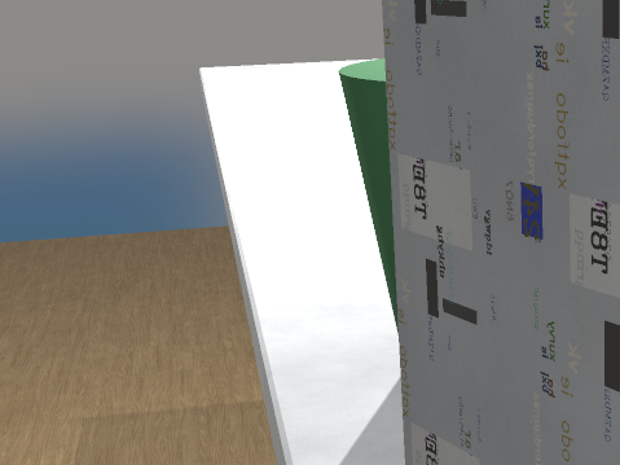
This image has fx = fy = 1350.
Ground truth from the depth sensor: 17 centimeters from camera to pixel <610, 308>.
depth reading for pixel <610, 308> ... 17 centimeters
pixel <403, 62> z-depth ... 21 centimeters
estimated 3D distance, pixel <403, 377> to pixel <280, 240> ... 36 centimeters
